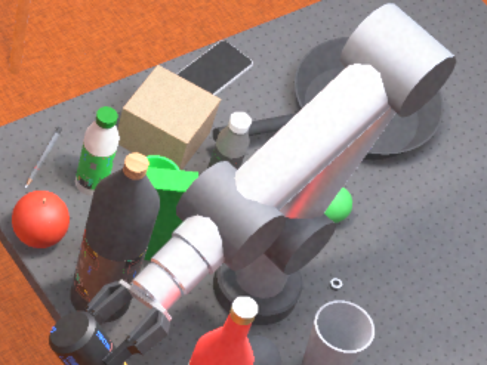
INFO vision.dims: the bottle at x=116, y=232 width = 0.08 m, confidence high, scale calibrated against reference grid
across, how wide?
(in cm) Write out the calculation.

Actual span ≈ 8.0 cm (your figure)
So the width is 8.0 cm.
